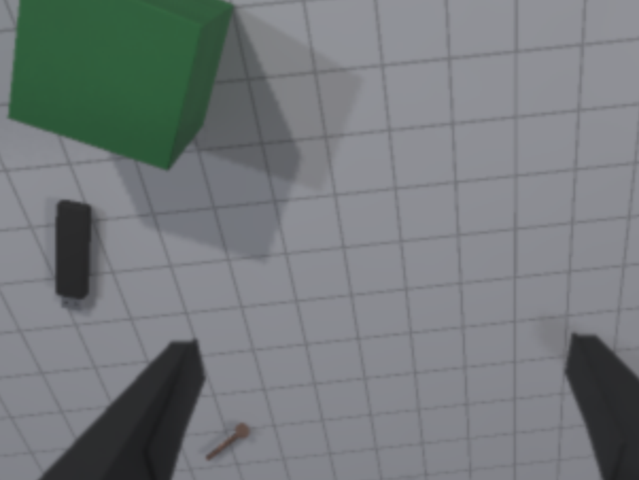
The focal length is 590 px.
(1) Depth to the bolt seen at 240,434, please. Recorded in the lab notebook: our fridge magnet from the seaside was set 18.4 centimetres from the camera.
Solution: 27.8 centimetres.
